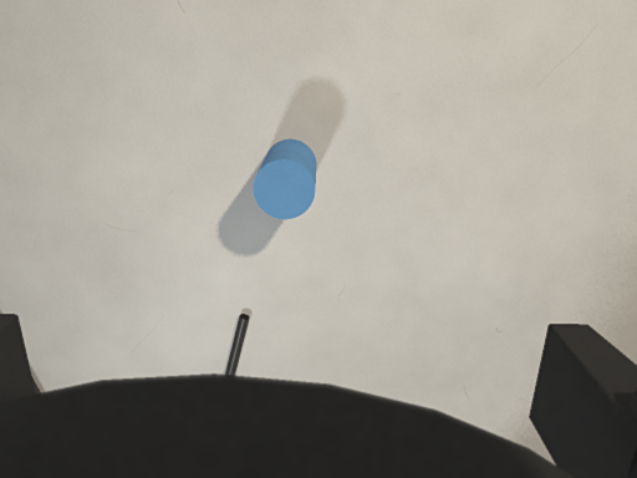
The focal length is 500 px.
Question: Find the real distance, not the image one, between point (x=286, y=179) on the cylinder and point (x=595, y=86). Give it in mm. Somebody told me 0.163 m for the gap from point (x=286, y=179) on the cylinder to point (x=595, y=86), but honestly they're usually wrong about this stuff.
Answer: 135mm.

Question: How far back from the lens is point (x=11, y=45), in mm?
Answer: 204mm.

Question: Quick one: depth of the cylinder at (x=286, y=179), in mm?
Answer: 183mm.

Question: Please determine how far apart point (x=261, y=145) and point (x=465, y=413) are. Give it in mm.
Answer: 180mm.

